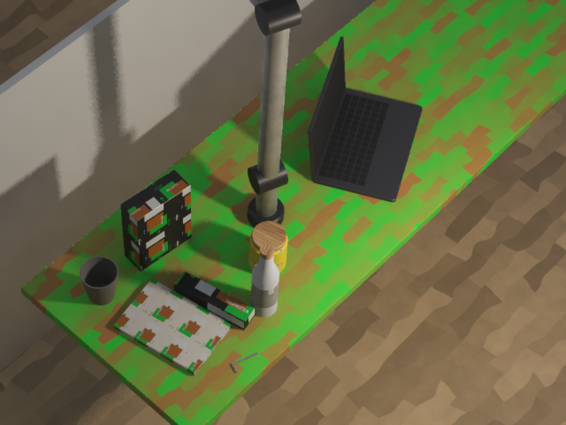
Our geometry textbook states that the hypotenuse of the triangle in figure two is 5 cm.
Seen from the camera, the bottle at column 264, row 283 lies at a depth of 329 cm.
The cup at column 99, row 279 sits 342 cm from the camera.
